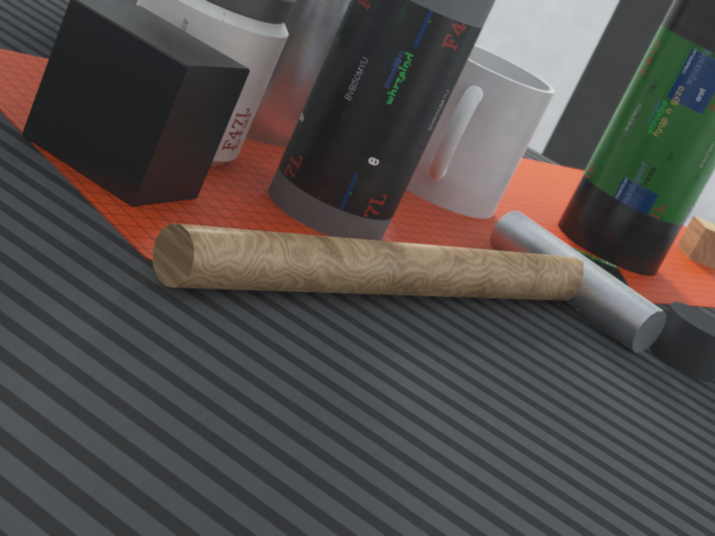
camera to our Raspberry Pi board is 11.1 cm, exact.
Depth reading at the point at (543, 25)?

roughly 402.9 cm

